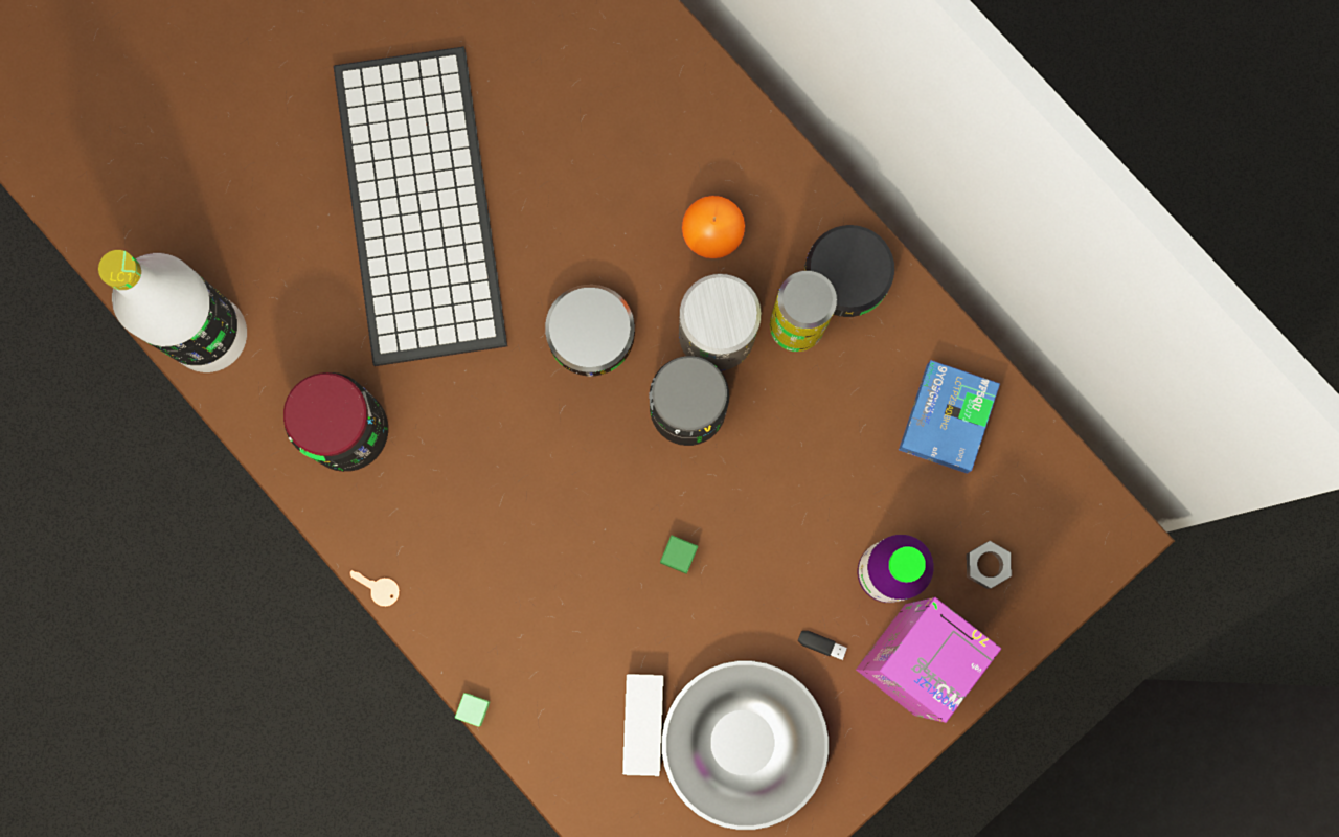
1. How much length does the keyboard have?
1 foot
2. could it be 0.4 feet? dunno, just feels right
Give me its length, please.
1 foot
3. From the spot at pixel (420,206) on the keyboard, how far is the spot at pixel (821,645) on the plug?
1.9 feet
